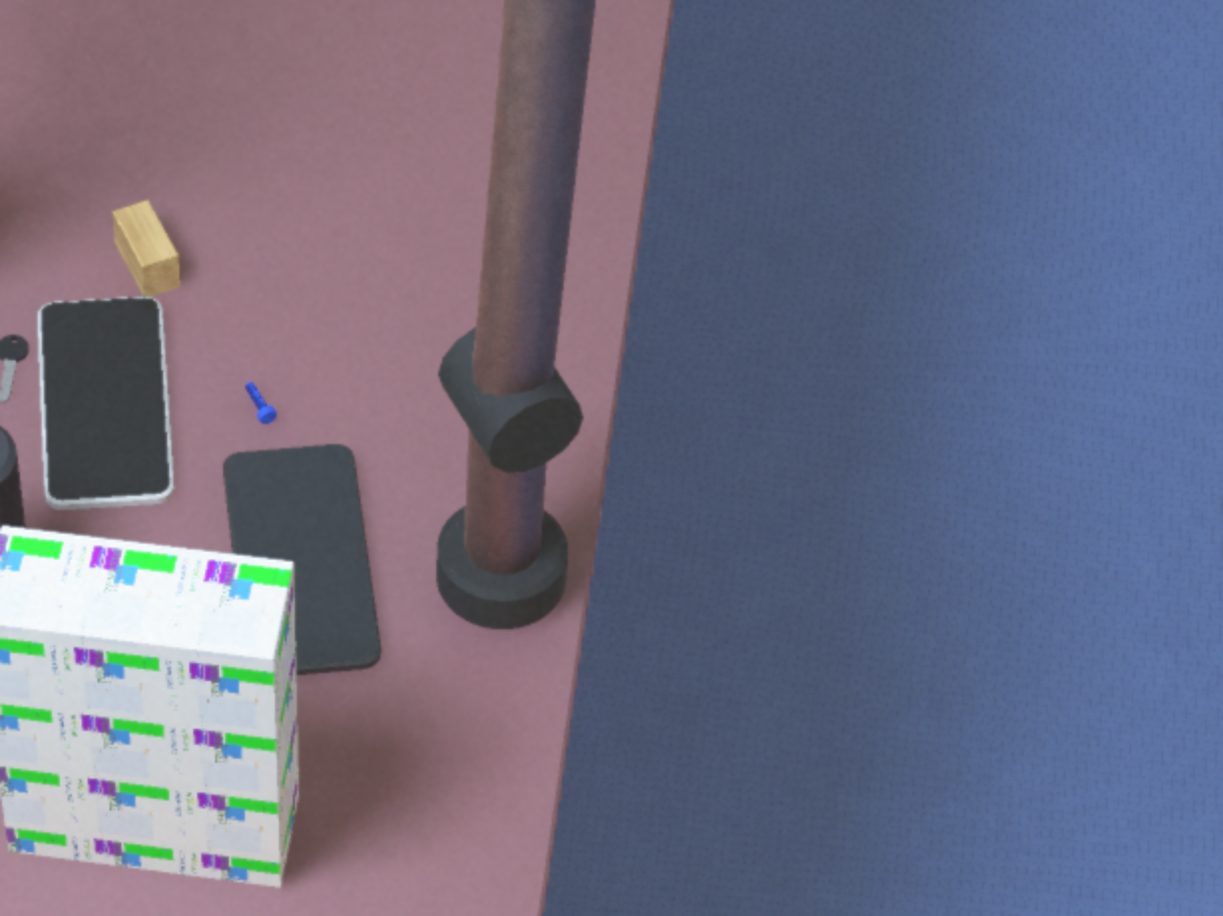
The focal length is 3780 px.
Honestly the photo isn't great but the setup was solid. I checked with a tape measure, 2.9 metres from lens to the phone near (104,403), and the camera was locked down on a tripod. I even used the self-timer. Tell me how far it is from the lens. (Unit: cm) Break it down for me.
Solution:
Depth = 290.0 cm (from the question)
No estimate is needed, so the answer is 290.0 cm.
